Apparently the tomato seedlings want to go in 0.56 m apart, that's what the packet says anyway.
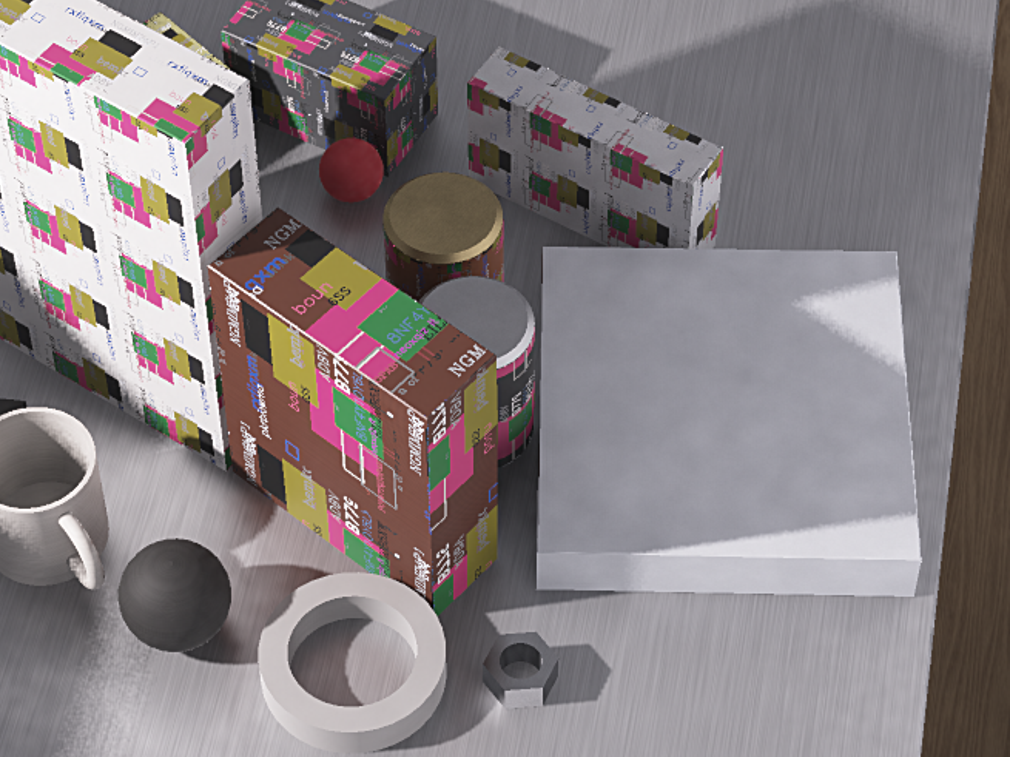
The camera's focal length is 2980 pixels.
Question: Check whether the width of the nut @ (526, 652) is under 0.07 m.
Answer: Yes.

